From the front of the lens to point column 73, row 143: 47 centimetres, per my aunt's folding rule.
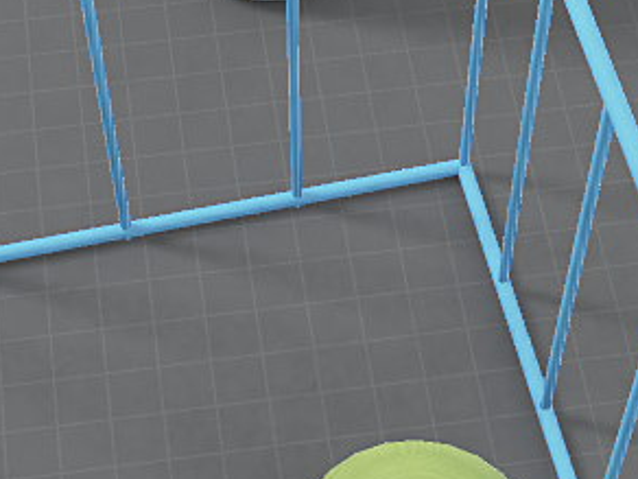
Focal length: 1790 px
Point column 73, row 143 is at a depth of 47 centimetres.
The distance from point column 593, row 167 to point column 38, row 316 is 16 centimetres.
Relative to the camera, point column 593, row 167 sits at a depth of 34.1 centimetres.
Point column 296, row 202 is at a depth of 45.5 centimetres.
